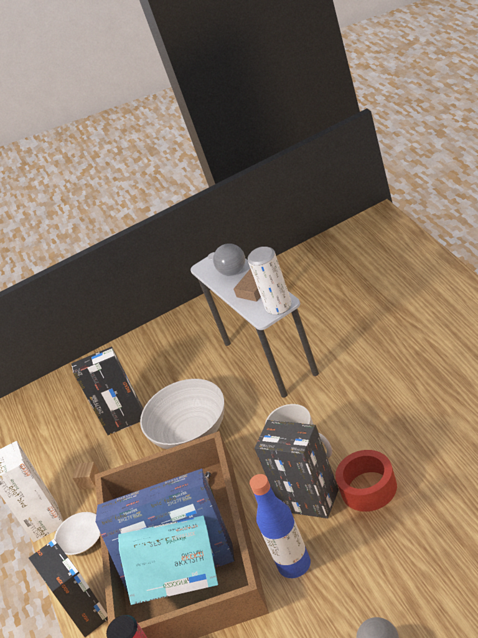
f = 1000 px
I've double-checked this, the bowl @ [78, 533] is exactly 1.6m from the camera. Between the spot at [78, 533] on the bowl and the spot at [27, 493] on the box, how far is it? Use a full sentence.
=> The Euclidean distance from the spot at [27, 493] on the box to the spot at [78, 533] on the bowl measures 0.11m.
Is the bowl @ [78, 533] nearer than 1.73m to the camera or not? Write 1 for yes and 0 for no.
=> 1
